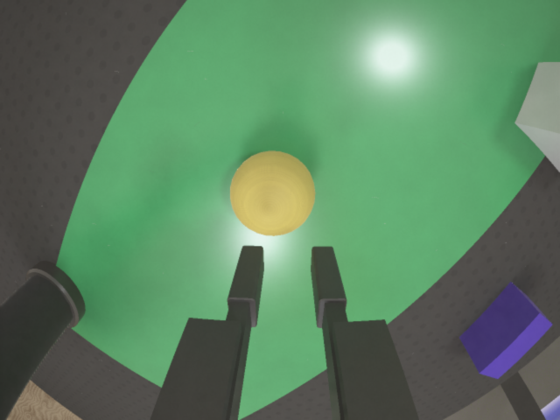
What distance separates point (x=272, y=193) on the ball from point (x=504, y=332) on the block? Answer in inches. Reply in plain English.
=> I get 11 in.
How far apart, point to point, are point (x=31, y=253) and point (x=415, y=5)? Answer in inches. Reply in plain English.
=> My estimate is 18 in.
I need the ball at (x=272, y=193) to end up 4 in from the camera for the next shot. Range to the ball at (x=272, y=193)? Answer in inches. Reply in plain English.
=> About 6 in from the camera.
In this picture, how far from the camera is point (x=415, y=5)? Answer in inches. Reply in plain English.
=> Around 6 in.
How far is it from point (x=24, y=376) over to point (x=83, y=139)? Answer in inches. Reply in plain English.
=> About 9 in.
